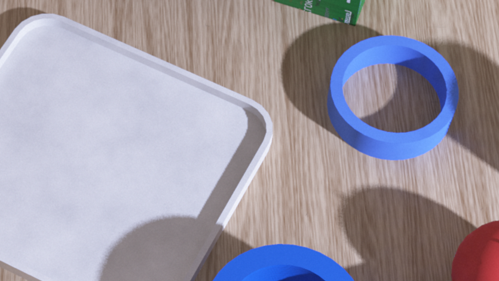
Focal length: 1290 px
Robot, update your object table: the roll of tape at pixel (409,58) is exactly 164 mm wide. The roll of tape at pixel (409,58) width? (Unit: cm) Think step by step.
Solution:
True size = 16.4 cm, as given
There's nothing to calculate: the width is 16.4 cm.
